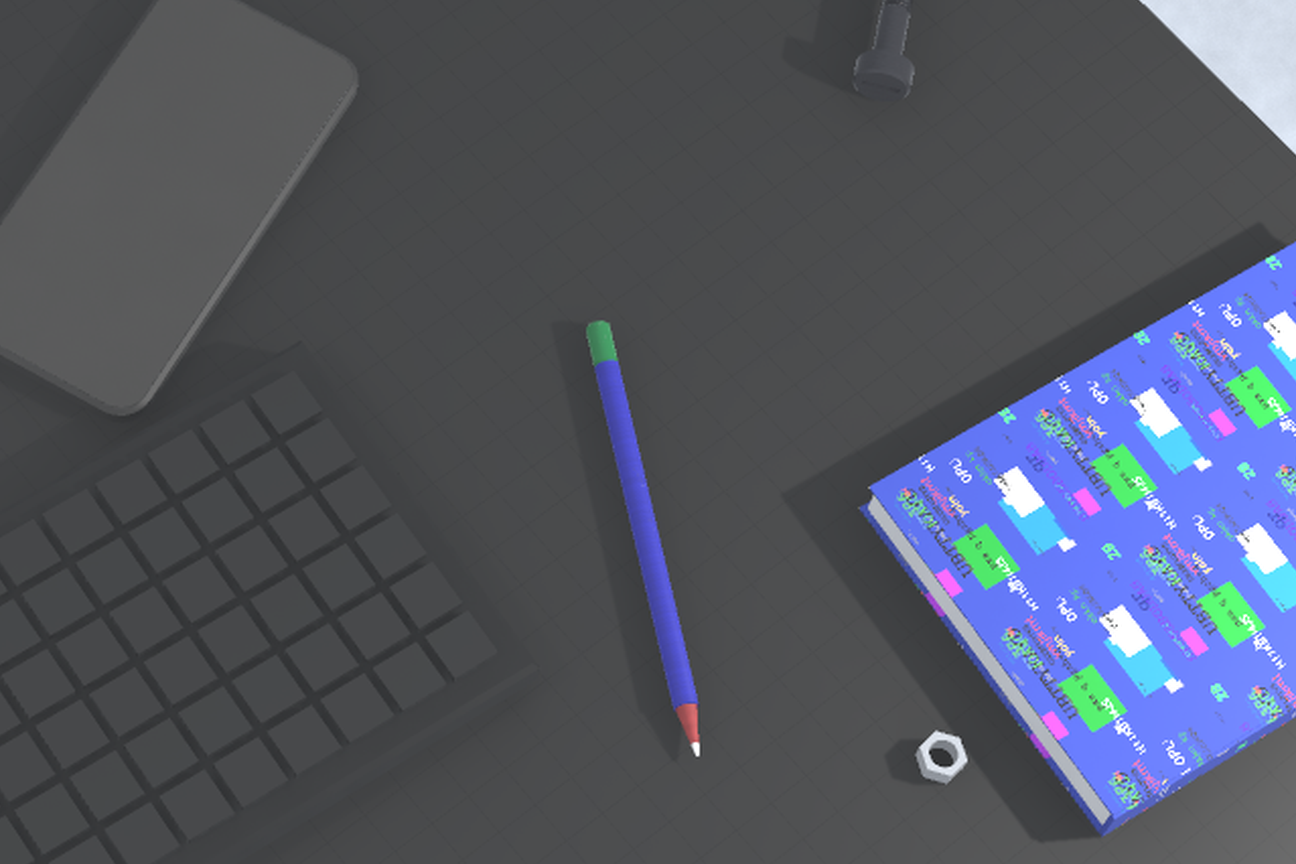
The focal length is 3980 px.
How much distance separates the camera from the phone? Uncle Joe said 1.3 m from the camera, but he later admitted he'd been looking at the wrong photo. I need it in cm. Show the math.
Real size ~ 7.4 cm
Edge pixels: (59, 136), (246, 260)
Size in the image = sqrt((246 - 59)**2 + (260 - 136)**2) = 224 px
Depth = focal length * real size / size in the image = 3980 * 7.4 / 224 = 131.5 cm
